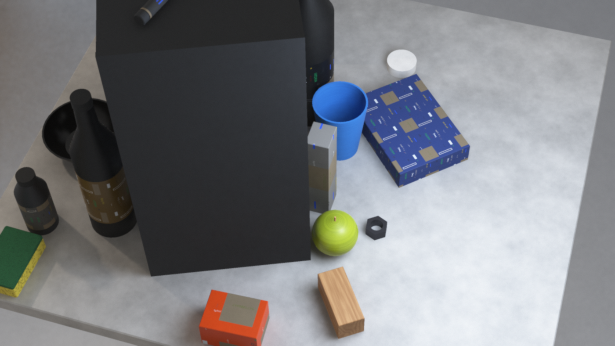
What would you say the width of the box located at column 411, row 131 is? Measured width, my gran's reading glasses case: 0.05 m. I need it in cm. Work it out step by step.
Depth ≈ 181.8 cm
Endpoints: (375, 153), (442, 109)
Apparent span = √((442 - 375)² + (153 - 109)²) = 80 px
Focal length ≈ 1080 px
Actual span = depth · apparent span / focal length = 181.8 · 80 / 1080 = 13.5 cm
